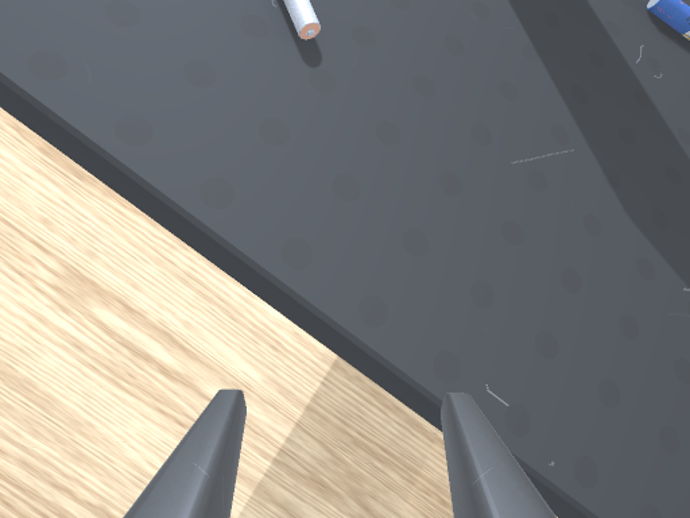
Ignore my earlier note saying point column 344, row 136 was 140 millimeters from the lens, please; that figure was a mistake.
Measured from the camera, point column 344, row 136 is 200 millimeters away.
